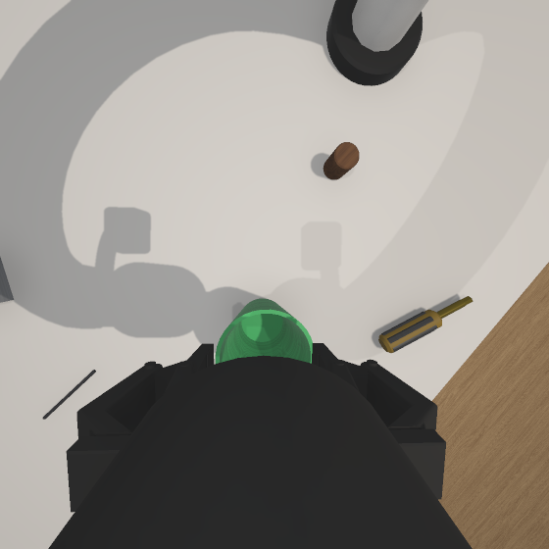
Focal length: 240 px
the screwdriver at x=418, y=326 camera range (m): 0.26
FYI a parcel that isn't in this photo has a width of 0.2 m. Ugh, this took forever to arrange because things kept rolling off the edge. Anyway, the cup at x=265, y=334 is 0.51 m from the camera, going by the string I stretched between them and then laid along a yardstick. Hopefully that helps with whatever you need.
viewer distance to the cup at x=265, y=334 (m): 0.51
